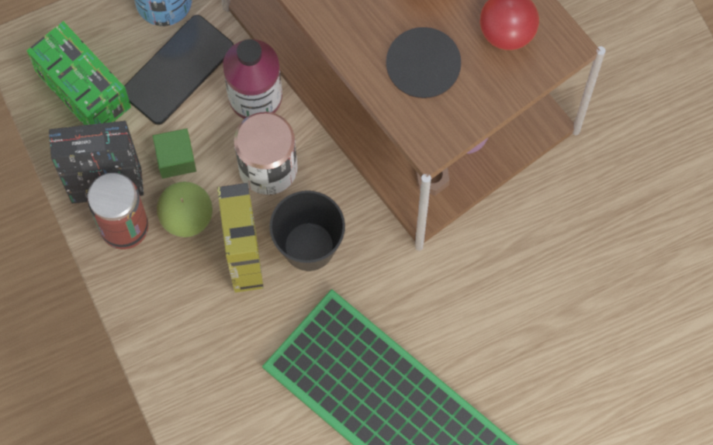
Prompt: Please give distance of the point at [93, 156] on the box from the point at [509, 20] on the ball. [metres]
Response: 0.52 metres

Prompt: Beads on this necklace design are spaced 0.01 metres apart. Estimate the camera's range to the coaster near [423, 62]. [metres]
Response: 2.25 metres

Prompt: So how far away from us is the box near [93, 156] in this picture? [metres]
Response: 2.33 metres

